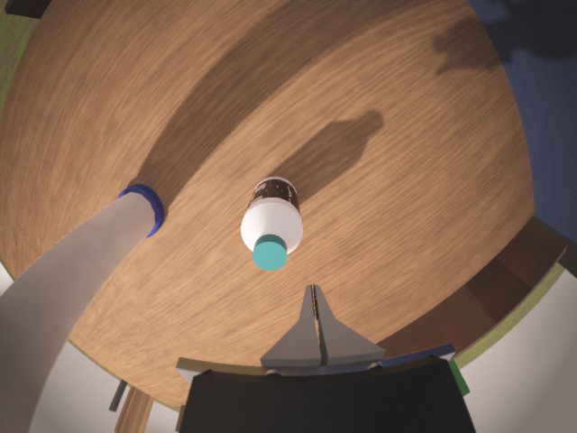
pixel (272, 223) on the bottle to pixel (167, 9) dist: 35 centimetres
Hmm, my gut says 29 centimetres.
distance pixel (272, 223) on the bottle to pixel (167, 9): 35 centimetres
